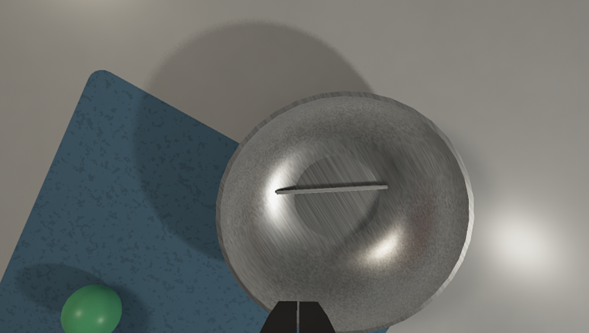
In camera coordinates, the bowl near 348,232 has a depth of 12 inches.
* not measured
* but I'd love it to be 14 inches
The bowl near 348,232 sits 12 inches from the camera.
